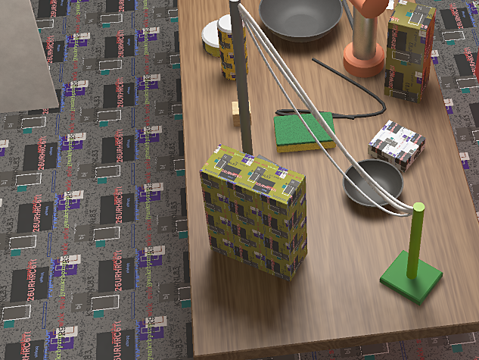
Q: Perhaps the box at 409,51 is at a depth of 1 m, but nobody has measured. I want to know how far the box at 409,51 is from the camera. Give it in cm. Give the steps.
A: Real size: about 8.3 cm
Opposite edges: (387, 49), (430, 53)
Apparent size = sqrt((430 - 387)^2 + (53 - 49)^2) = 43 px
Focal length: about 1010 px
Distance from the camera = focal length * real size / apparent size = 1010 * 8.3 / 43 = 195.0 cm
